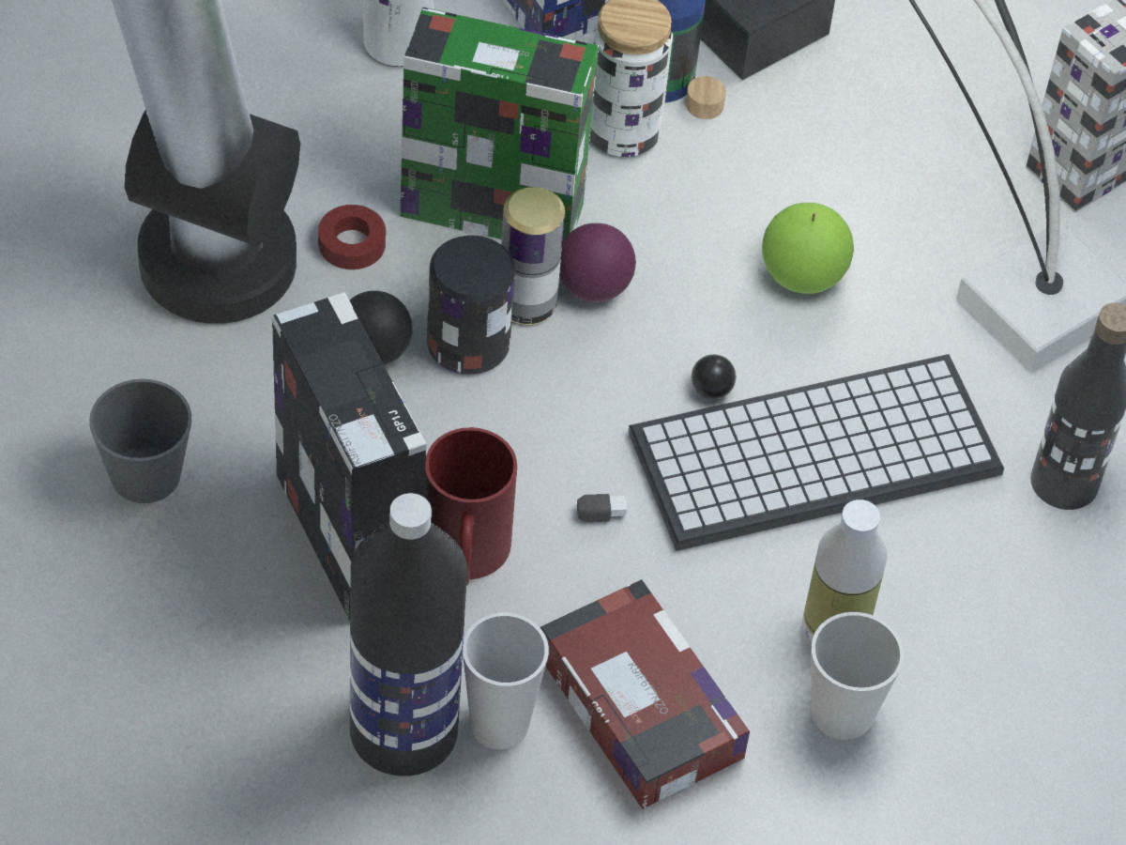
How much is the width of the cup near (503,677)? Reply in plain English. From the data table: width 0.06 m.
For the cup near (503,677), the width is 0.06 m.
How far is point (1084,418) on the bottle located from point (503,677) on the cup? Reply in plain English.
As the crow flies, point (1084,418) on the bottle to point (503,677) on the cup is 0.54 m.
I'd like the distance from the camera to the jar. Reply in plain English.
Relative to the camera, the jar sits at a depth of 2.86 m.
